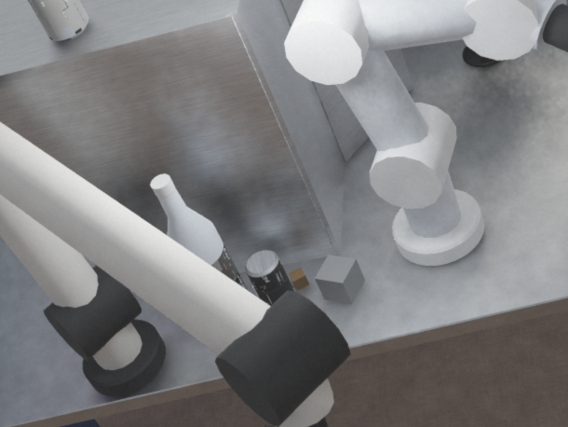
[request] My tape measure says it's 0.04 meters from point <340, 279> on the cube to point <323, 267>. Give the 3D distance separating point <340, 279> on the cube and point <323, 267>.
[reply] 0.04 meters
